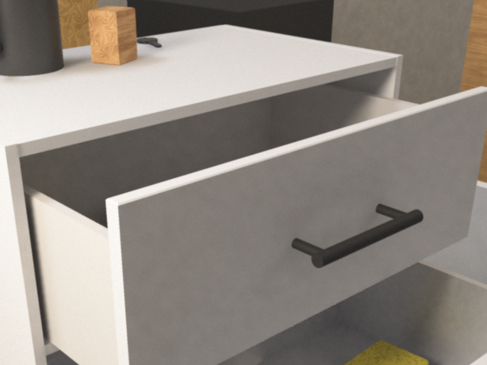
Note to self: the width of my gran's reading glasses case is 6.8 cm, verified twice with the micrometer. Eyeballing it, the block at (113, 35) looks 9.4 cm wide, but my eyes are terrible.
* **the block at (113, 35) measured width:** 4.3 cm
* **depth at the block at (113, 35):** 67.5 cm
